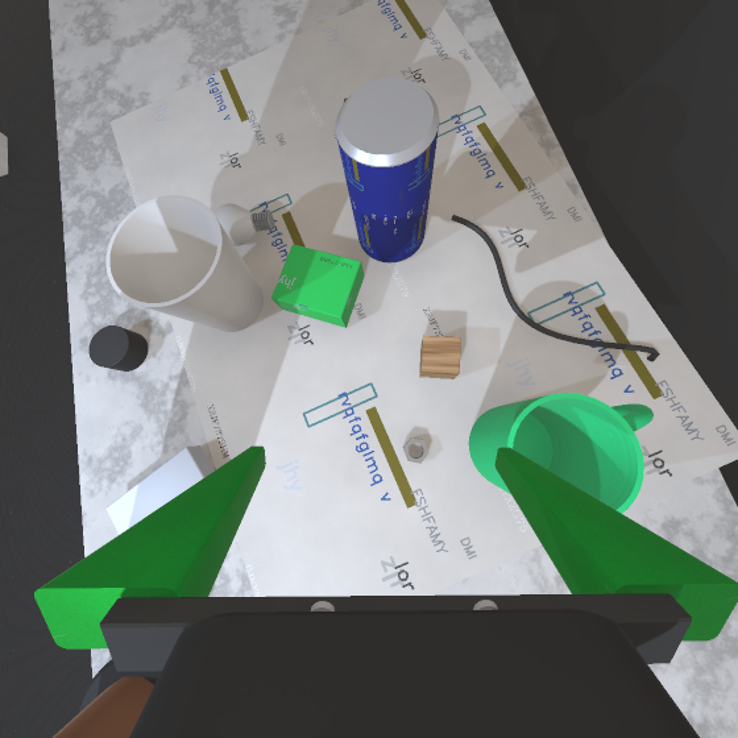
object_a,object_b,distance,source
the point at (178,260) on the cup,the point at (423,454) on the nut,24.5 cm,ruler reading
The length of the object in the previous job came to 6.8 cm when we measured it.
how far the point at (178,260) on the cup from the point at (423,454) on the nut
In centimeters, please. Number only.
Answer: 24.5
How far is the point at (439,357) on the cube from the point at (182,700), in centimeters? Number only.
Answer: 20.7
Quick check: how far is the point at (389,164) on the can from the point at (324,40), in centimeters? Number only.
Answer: 29.5
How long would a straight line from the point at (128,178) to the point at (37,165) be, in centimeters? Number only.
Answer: 131.7
